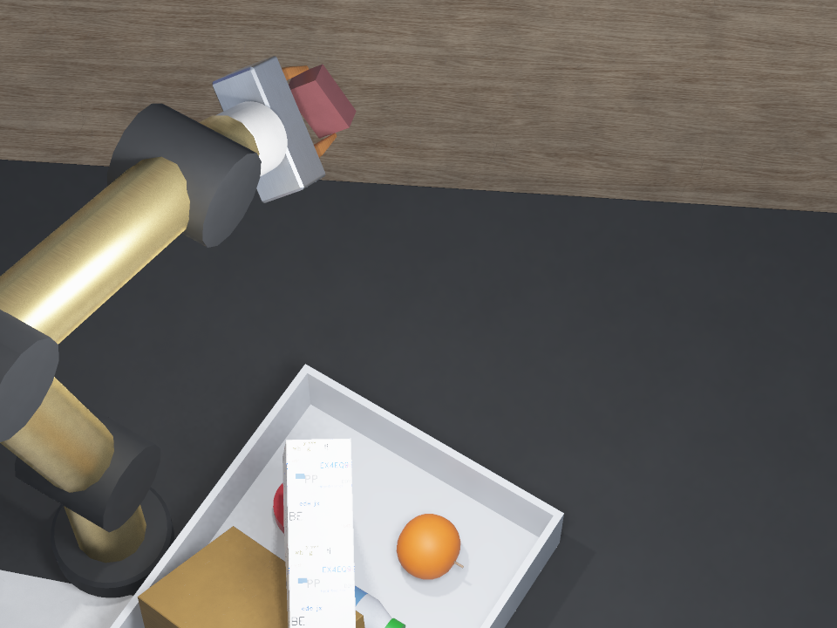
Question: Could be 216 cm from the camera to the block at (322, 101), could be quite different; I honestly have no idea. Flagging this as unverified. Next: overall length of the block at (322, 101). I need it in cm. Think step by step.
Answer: Distance ≈ 202.2 cm
Opposite edges: (301, 73), (341, 130)
Apparent span = √((341 - 301)² + (130 - 73)²) = 70 px
Focal length ≈ 2120 px
Real span = distance × apparent span / focal length = 202.2 × 70 / 2120 = 6.7 cm
